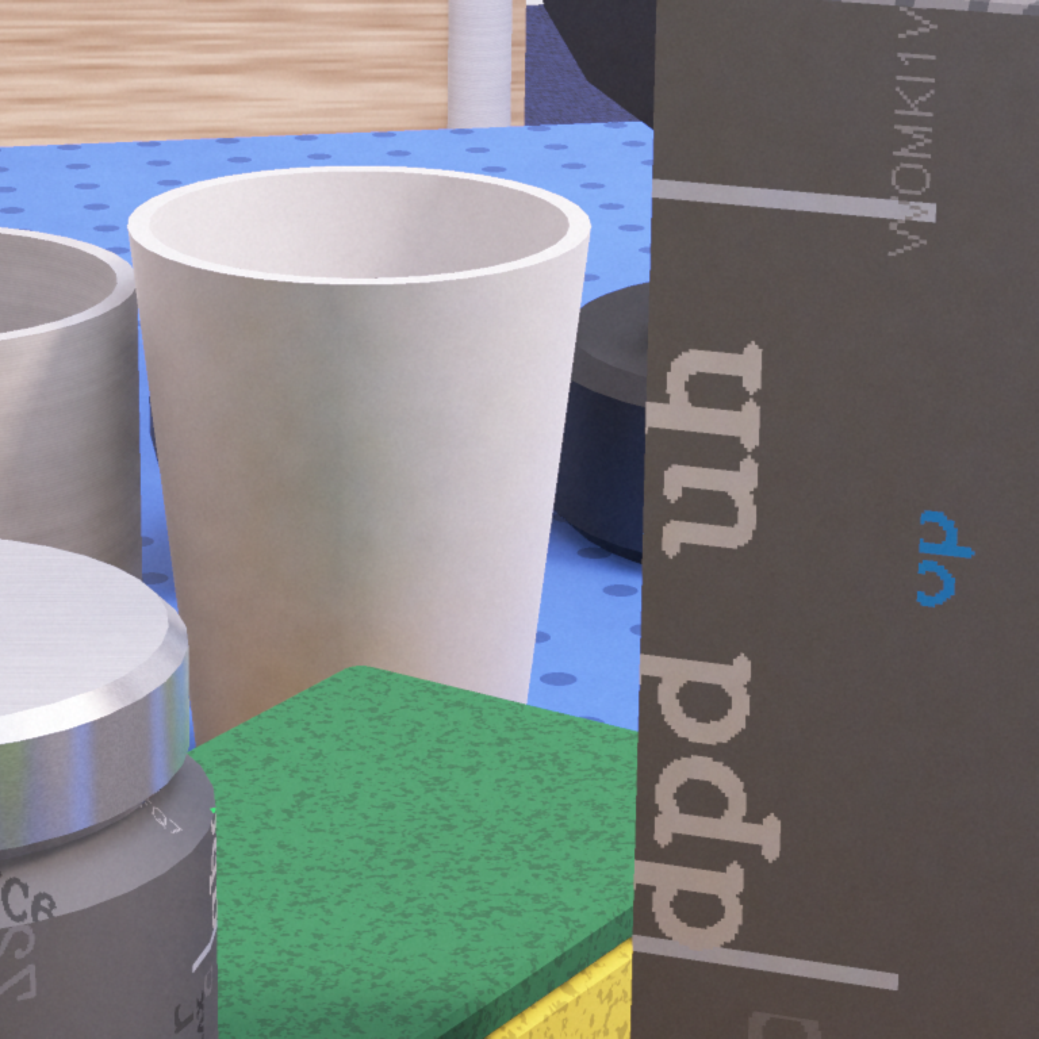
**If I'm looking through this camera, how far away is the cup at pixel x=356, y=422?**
569 millimetres.

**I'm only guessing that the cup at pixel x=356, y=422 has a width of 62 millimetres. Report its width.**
59 millimetres.

